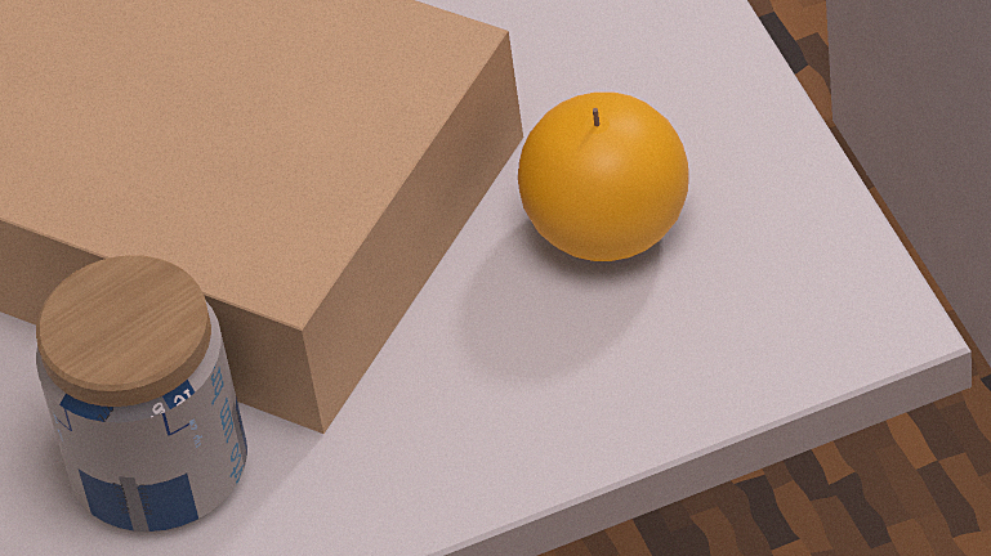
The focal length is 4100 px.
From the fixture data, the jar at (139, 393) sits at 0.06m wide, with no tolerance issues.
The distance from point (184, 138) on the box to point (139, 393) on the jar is 0.12m.
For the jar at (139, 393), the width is 0.06m.
